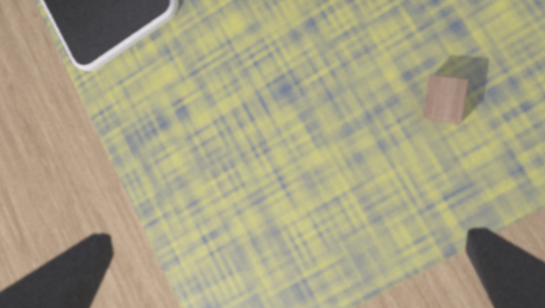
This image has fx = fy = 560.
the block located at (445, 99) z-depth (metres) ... 0.276
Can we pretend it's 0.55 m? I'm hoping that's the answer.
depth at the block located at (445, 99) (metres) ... 0.276
